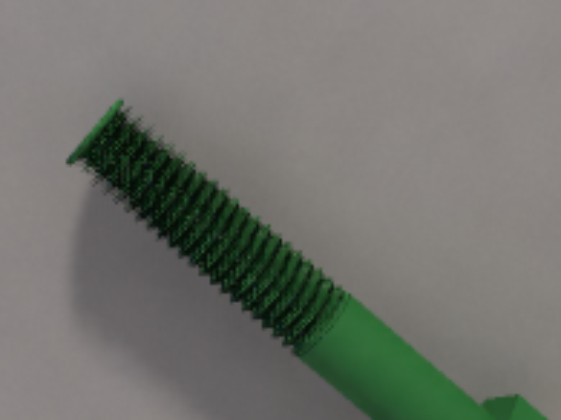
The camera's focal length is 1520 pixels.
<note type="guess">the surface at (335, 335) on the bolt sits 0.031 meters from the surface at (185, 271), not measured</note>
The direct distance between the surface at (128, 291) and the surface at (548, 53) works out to 0.069 meters.
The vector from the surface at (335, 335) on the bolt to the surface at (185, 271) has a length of 0.027 meters.
